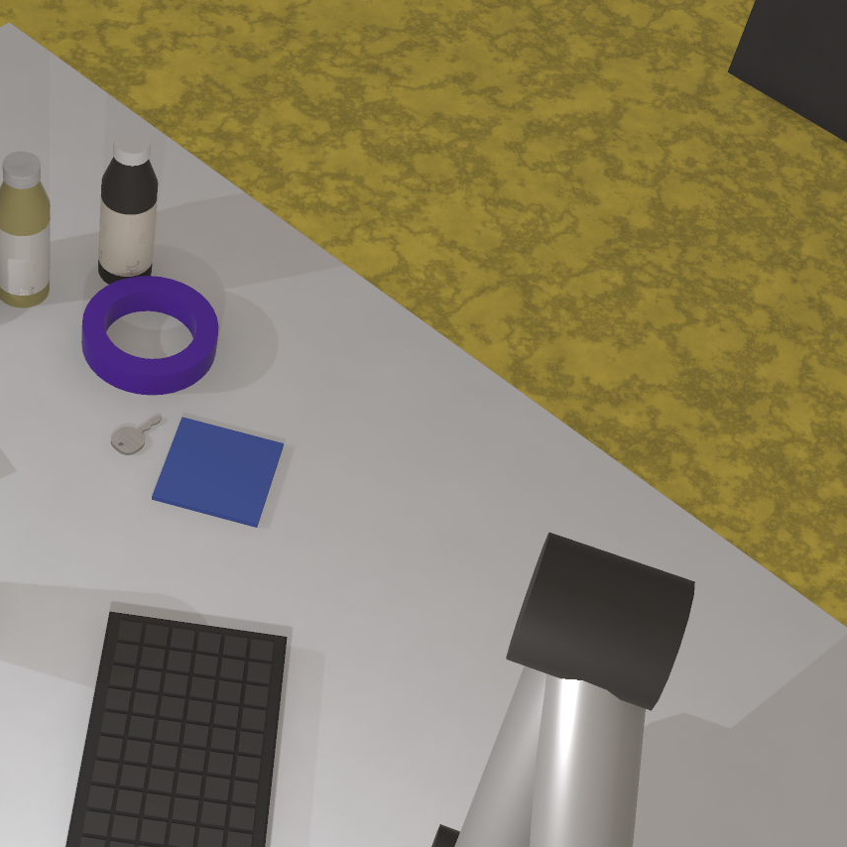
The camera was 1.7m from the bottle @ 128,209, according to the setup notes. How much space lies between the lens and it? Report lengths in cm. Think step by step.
Distance from the camera ≈ 170.0 cm (your figure)
No estimate is needed, so the answer is 170.0 cm.
